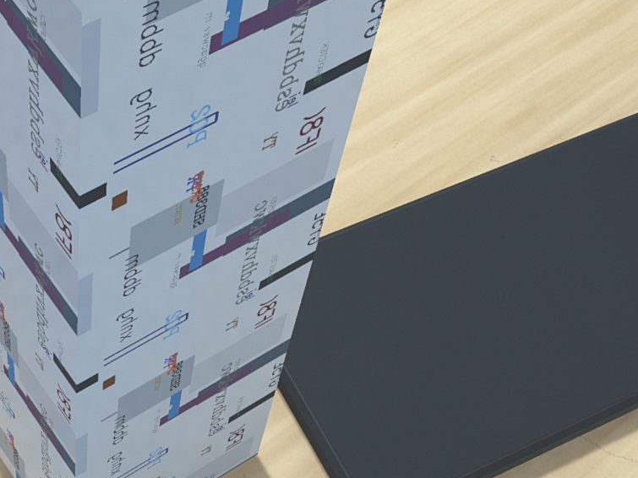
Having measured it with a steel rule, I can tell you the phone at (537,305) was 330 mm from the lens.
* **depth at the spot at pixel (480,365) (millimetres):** 319
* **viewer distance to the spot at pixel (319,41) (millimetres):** 184
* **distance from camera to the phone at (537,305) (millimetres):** 330
